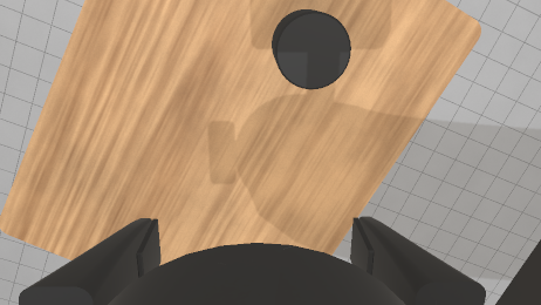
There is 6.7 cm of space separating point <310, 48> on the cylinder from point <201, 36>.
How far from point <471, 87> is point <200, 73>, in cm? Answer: 16.2
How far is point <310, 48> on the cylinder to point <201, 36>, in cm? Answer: 6.7
